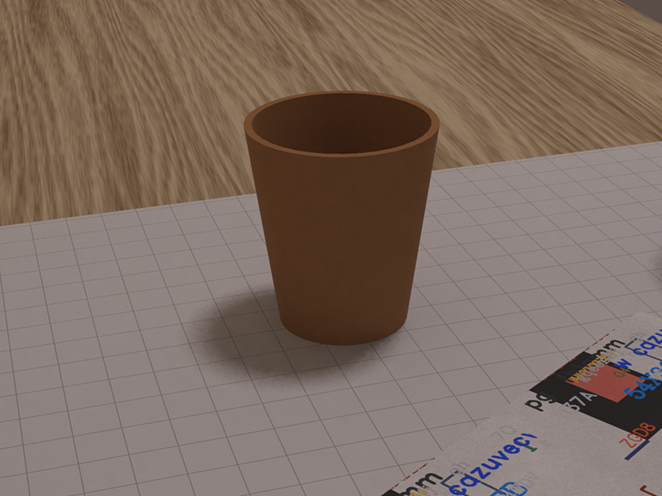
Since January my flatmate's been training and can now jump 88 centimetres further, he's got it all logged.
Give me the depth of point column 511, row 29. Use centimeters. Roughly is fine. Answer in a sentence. The depth of point column 511, row 29 is 86 centimetres.
